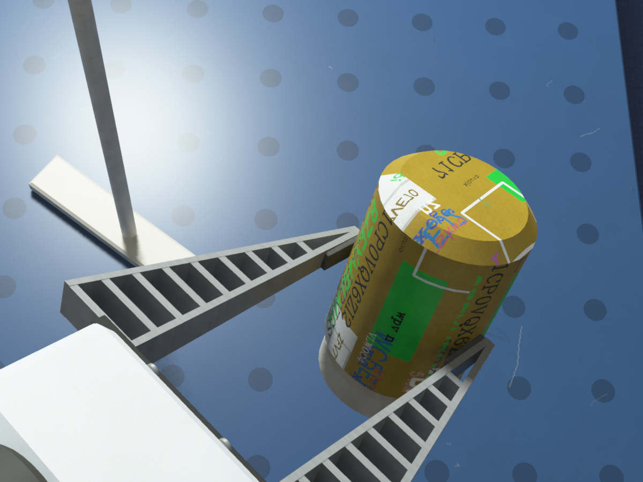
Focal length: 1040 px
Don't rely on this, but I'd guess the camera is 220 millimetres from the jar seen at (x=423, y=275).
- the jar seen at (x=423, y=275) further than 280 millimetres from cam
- Yes.
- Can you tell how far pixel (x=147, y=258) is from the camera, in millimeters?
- About 720 millimetres.
